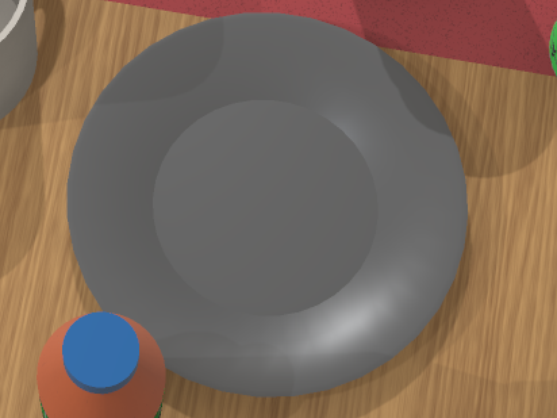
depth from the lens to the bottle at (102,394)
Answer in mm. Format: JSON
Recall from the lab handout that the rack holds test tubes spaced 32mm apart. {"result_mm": 727}
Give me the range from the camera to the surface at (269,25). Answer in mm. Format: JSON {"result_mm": 916}
